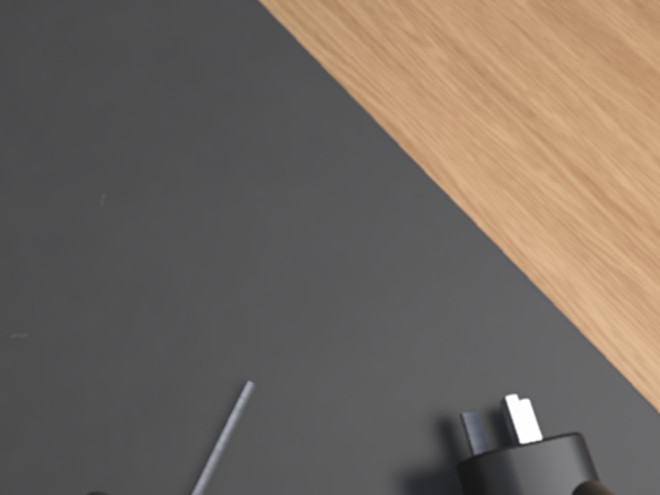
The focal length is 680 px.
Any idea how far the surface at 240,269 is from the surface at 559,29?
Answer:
124.1 cm
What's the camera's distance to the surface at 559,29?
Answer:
136.3 cm
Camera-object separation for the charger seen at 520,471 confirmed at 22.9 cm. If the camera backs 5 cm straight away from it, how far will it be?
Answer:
27.9 cm
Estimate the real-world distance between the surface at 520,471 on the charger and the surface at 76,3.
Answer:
30.4 cm
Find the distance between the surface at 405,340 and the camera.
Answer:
28.7 cm
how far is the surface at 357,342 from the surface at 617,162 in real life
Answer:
104.8 cm
